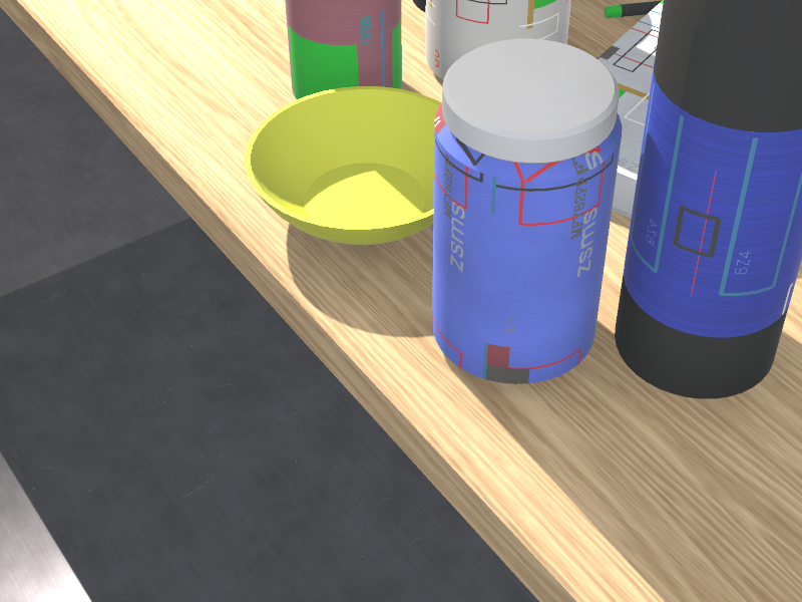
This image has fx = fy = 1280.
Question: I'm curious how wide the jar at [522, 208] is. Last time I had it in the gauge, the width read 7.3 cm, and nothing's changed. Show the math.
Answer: Physical size = 7.3 cm (given)
No estimate is needed, so the answer is 7.3 cm.
